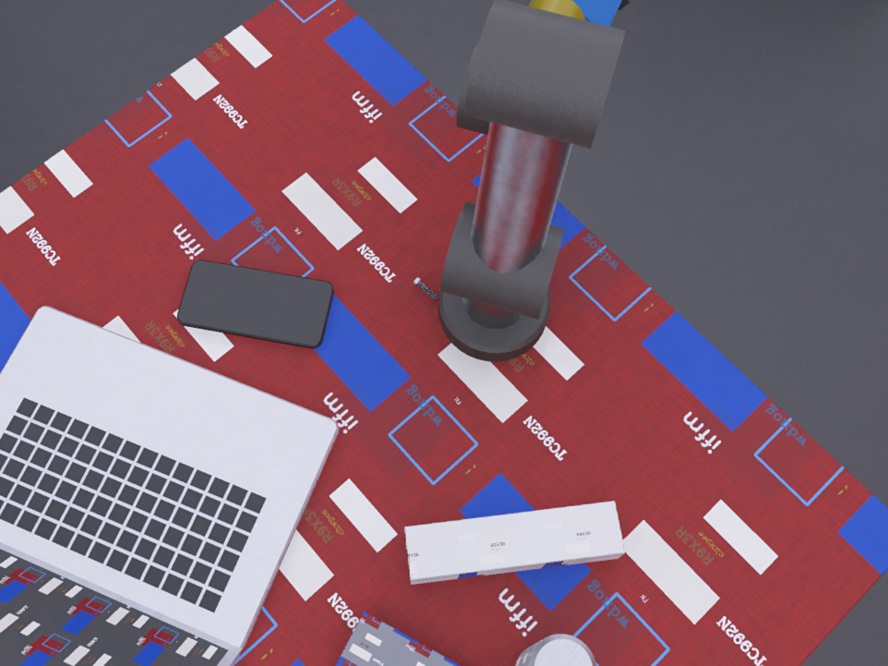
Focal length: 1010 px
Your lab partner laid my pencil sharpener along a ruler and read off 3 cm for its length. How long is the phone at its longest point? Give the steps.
Depth ≈ 103.6 cm
Endpoints: (184, 290), (327, 316)
Apparent size = √((327 - 184)² + (316 - 290)²) = 145 px
Physical size = depth × apparent size / focal length = 103.6 × 145 / 1010 = 14.9 cm
